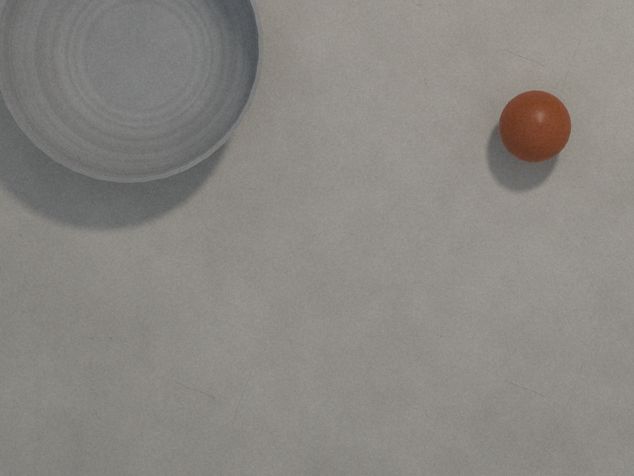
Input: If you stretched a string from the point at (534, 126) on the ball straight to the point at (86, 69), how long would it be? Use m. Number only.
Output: 0.297
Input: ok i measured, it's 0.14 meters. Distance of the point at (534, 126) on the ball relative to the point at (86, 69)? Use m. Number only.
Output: 0.14
